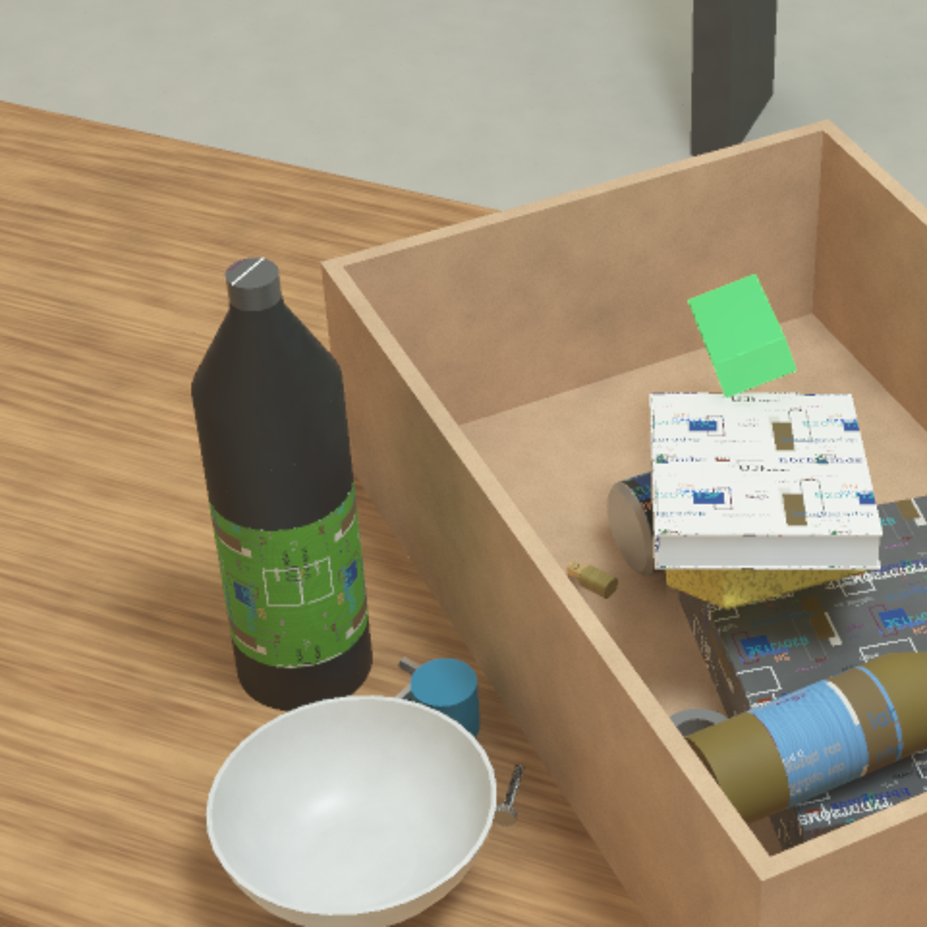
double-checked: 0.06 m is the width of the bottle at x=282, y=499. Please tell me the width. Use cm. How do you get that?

True size ≈ 6.0 cm (as stated)
No estimate is needed, so the answer is 6.0 cm.
